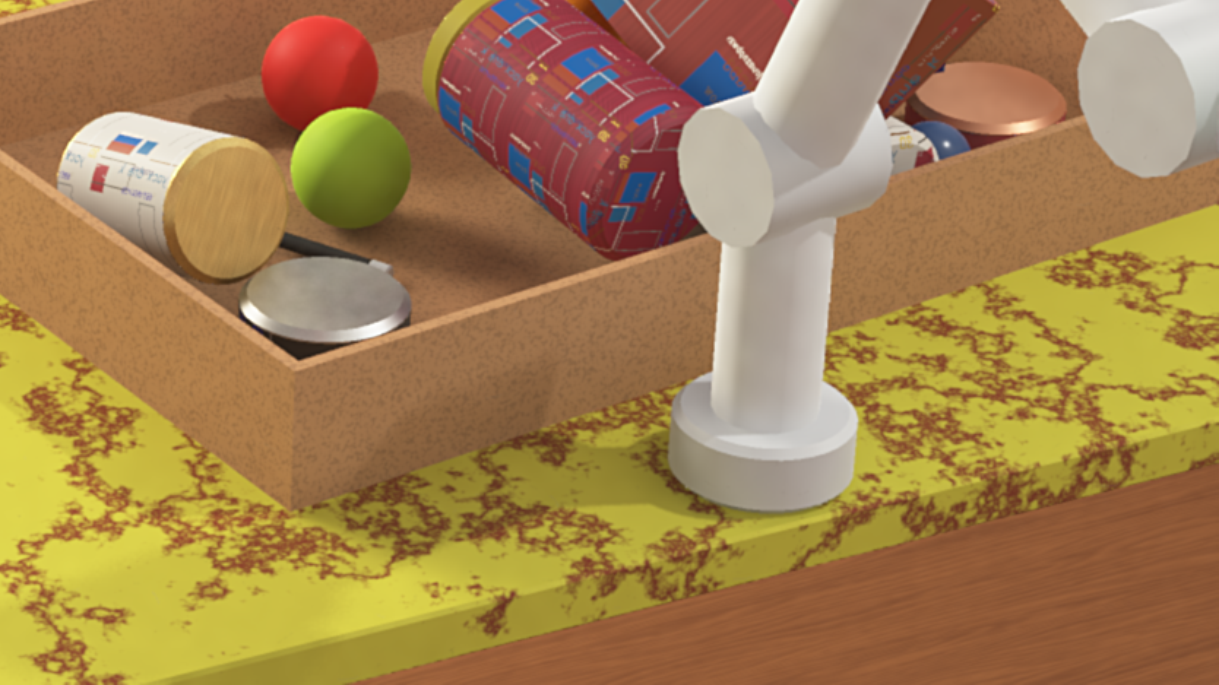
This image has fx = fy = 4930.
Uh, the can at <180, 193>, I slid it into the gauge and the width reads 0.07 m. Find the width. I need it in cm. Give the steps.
Actual size: about 7.0 cm (your figure)
Answer: 7.0 cm
